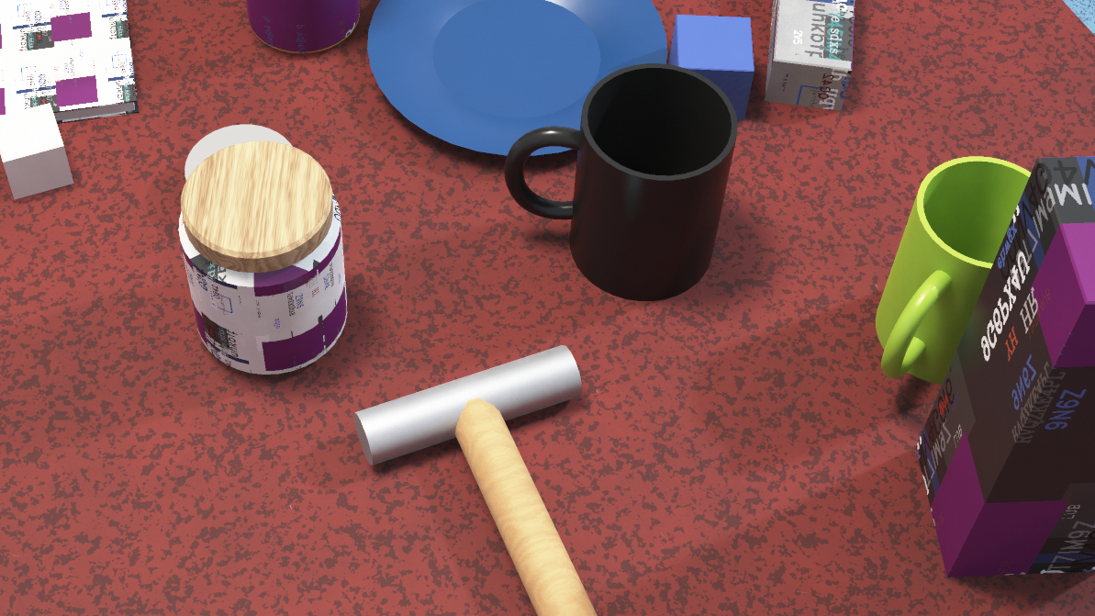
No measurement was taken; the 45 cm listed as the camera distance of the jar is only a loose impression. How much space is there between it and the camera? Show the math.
Actual size: about 7.5 cm
Edges: (186, 272), (341, 242)
Apparent size = sqrt((341 - 186)^2 + (272 - 242)^2) = 158 px
Focal length: about 1740 px
Distance = focal length * actual size / apparent size = 1740 * 7.5 / 158 = 82.6 cm
